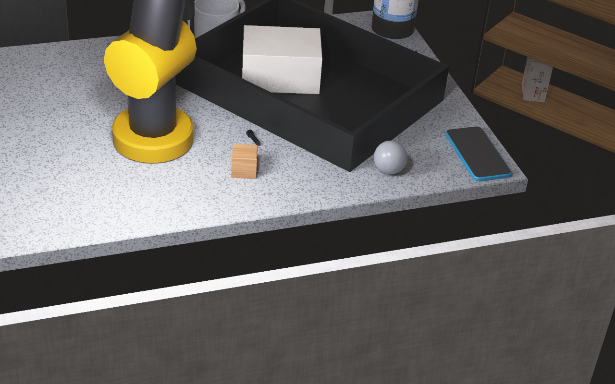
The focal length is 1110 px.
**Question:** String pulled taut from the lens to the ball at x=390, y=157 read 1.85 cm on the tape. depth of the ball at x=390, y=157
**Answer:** 1.85 cm can't be right. It looks like about 1.85 meters.

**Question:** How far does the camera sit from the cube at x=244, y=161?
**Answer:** 1.83 meters

